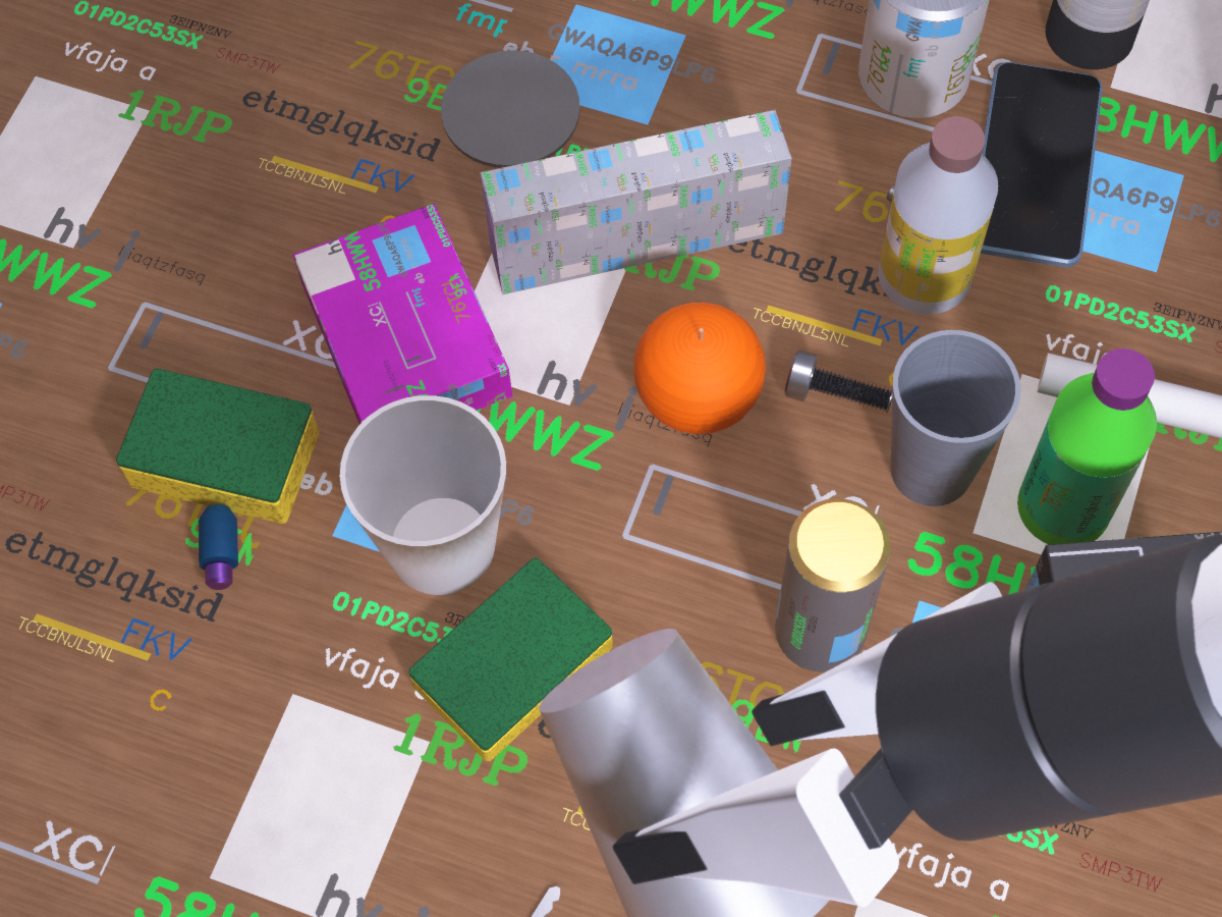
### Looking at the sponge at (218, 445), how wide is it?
Roughly 7.3 cm

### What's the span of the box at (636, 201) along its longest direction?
Roughly 18.7 cm

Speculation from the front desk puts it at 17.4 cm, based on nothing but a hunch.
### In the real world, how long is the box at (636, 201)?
Roughly 18.7 cm

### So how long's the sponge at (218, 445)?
Roughly 10.7 cm

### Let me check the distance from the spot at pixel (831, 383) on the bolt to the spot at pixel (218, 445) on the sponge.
Roughly 37 cm

